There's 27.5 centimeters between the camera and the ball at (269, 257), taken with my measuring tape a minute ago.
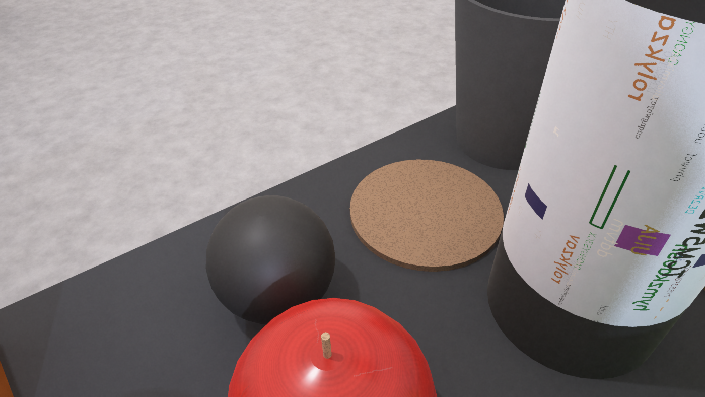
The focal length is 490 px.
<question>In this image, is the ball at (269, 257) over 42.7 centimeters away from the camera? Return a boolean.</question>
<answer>False</answer>
